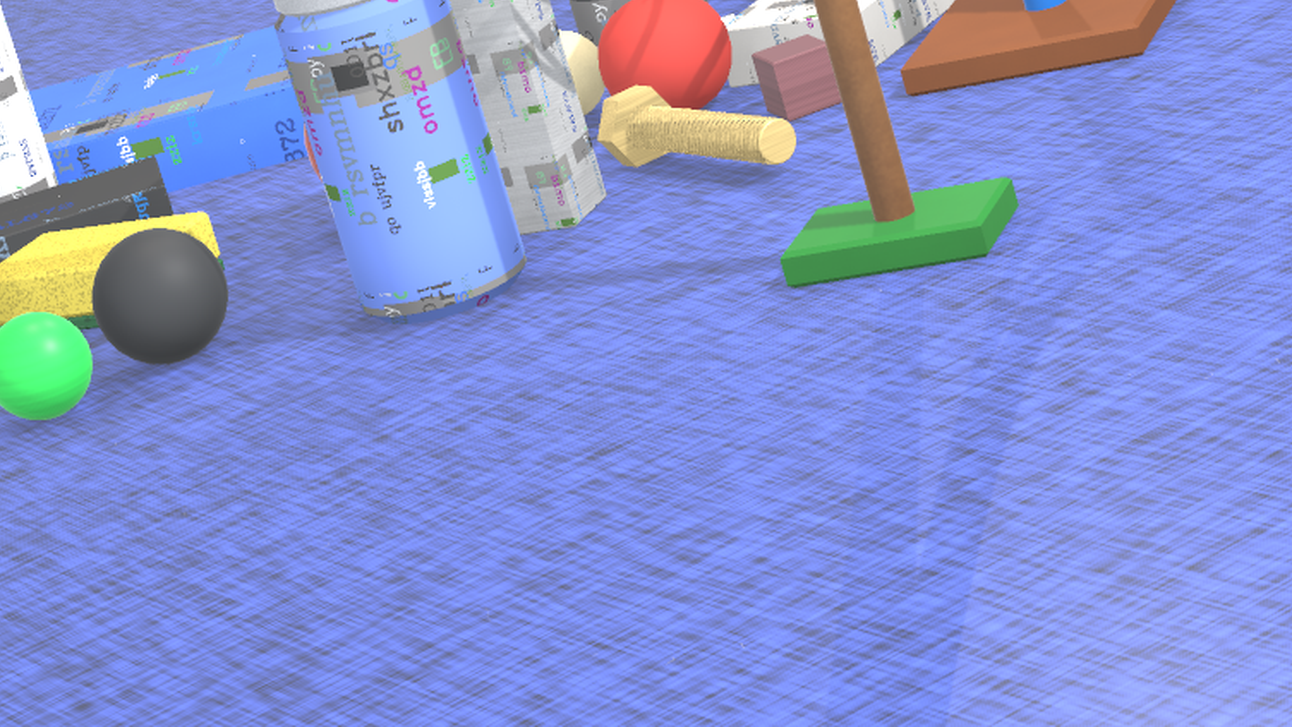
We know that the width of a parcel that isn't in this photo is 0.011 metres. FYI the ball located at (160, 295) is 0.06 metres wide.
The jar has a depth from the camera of 1.77 metres.
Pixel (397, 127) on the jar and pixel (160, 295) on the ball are 0.14 metres apart.
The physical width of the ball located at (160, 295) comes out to 0.06 metres.
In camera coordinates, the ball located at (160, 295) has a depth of 1.81 metres.
